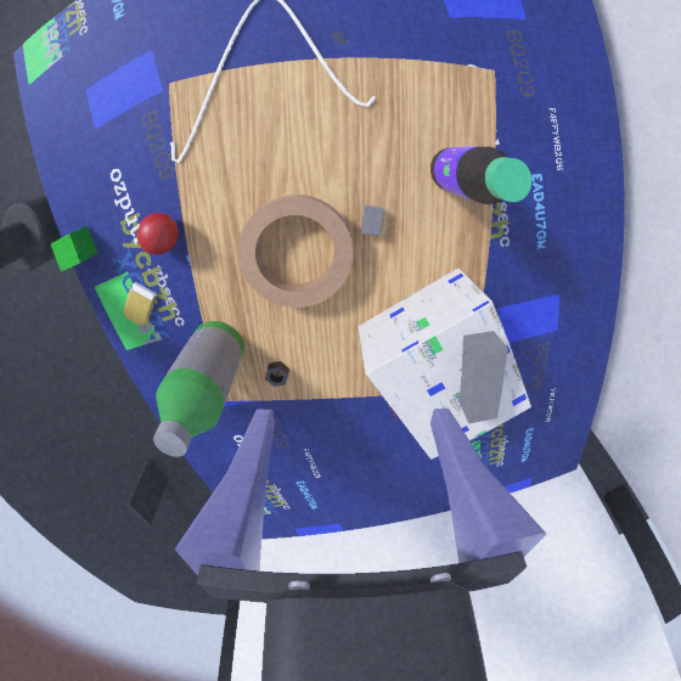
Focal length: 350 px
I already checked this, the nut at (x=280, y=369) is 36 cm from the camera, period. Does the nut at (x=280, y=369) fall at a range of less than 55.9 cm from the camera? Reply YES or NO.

YES

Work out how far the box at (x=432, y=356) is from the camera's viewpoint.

The camera is 27.3 cm from the box at (x=432, y=356).

